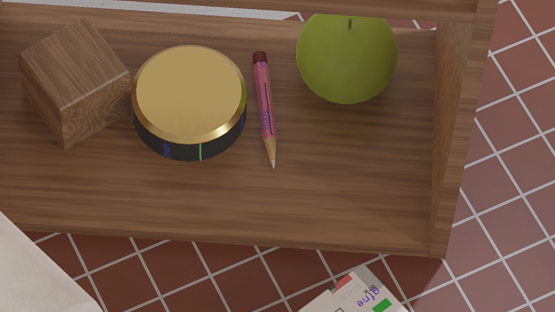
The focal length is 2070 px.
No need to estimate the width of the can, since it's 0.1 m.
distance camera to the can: 1.81 m
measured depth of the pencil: 1.85 m
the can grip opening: 0.1 m
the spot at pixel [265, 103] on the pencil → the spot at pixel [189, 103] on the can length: 0.08 m
